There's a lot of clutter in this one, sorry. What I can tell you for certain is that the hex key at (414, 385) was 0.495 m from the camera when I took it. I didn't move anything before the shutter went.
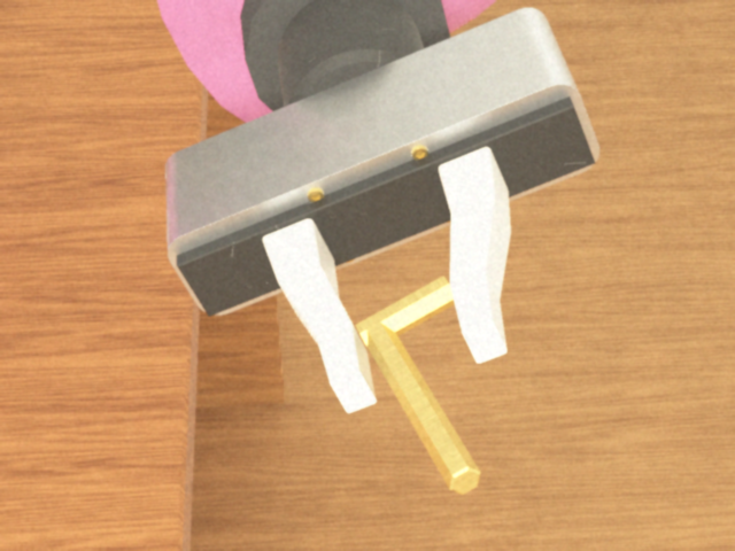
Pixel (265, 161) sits 0.594 m from the camera.
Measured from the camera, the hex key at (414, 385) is 0.495 m away.
